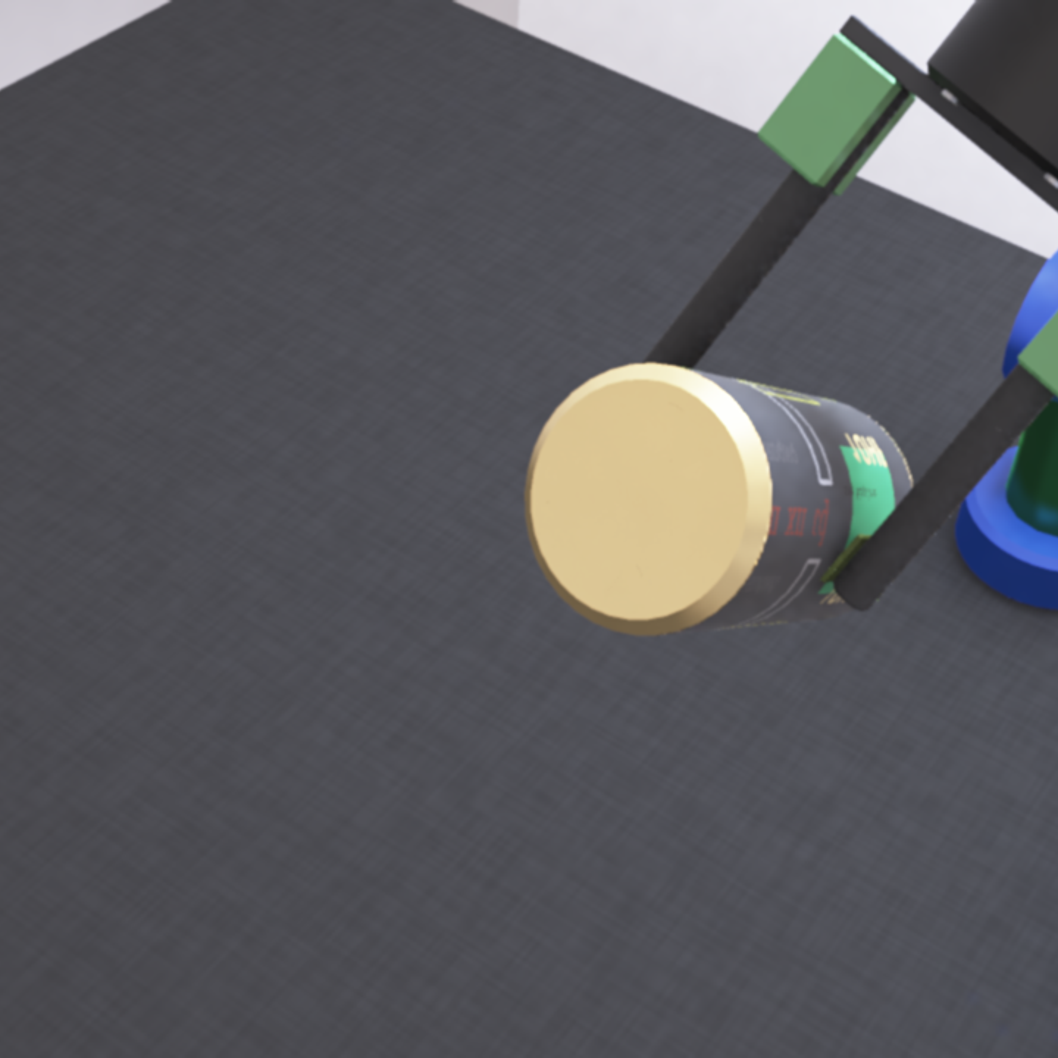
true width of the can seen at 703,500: 6.3 centimeters
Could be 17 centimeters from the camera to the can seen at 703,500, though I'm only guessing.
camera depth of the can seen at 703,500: 44.3 centimeters
